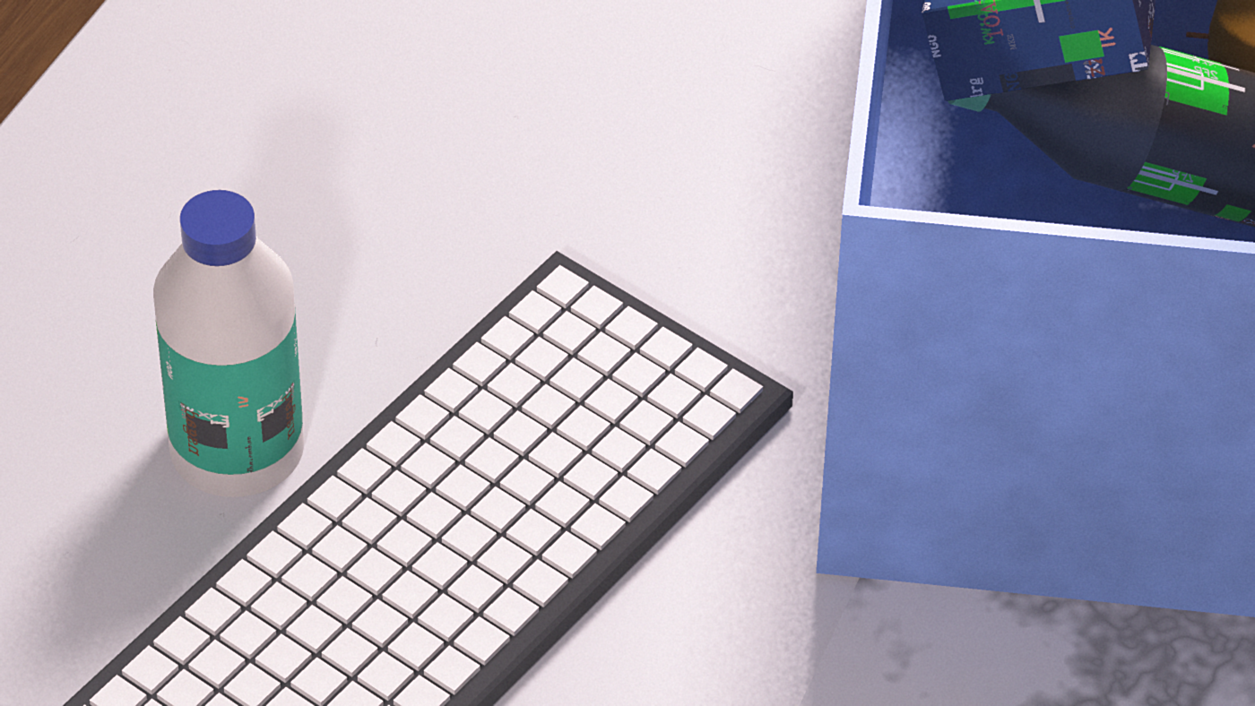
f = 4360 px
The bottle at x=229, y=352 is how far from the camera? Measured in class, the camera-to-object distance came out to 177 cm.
177 cm

